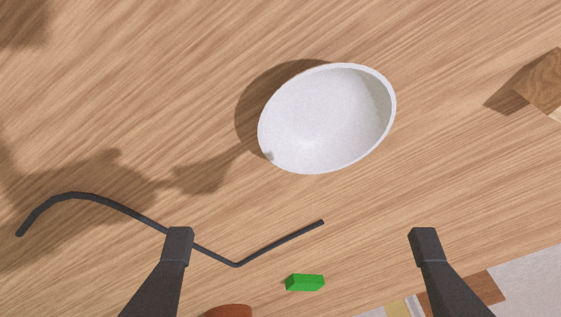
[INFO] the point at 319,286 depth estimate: 43 centimeters
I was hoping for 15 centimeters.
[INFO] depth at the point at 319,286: 43 centimeters
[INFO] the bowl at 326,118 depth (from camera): 22 centimeters
